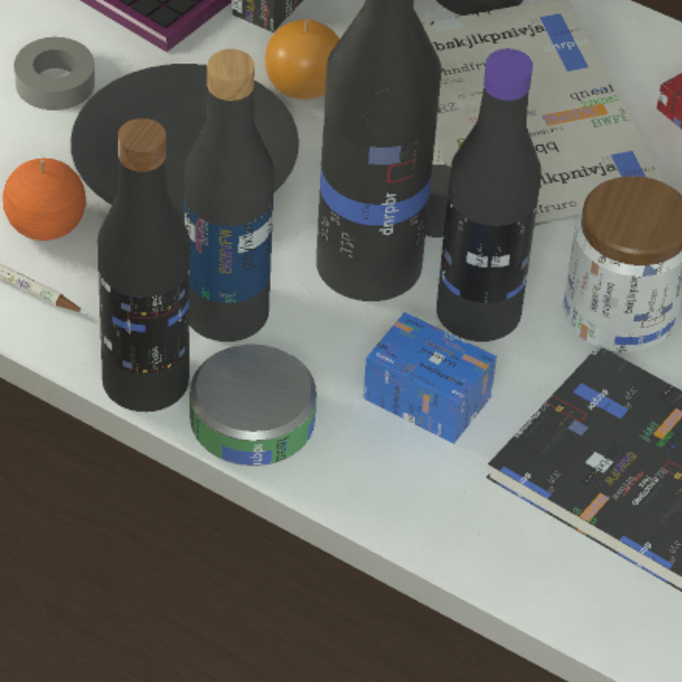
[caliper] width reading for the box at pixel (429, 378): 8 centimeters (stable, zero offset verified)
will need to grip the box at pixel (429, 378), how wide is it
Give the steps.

True size ≈ 8.0 cm (given)
Answer: 8.0 cm
